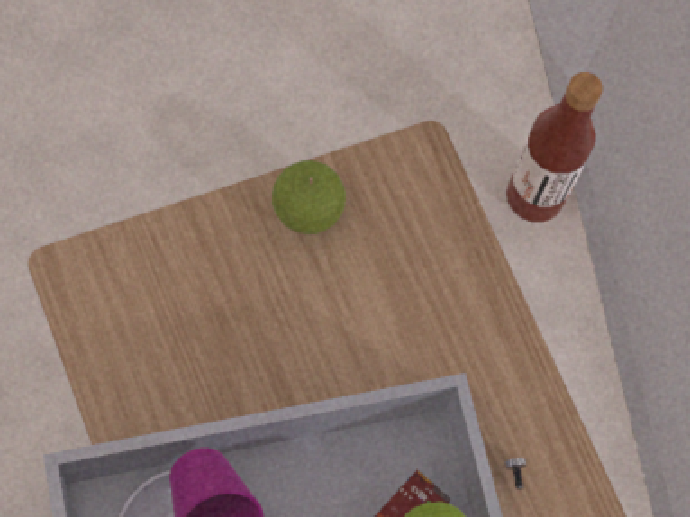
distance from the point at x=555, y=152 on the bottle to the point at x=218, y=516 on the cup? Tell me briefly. I'd say 45 cm.
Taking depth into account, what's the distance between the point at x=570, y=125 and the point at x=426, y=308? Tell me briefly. About 24 cm, straight-line.
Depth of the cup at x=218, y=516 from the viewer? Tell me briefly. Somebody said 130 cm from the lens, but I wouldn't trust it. About 136 cm from the camera.
